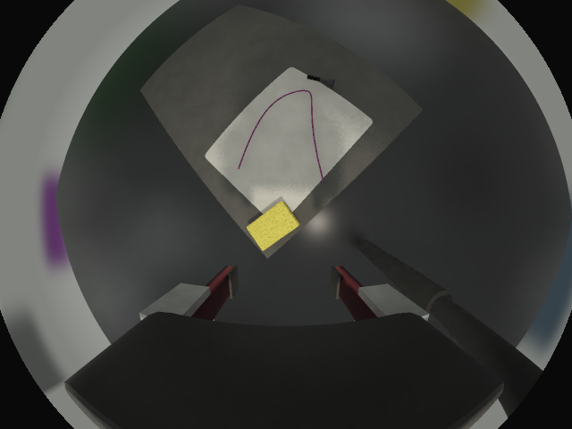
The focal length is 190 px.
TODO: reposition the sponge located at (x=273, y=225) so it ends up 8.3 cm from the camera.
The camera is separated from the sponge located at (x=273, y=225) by 36.7 cm.
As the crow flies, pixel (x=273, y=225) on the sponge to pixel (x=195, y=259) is 128.4 cm.
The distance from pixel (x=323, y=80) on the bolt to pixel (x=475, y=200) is 167 cm.
